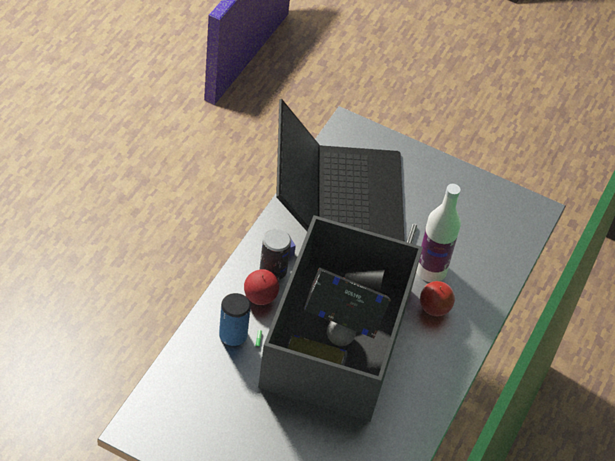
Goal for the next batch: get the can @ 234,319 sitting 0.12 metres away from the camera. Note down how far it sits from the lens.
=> 3.01 metres
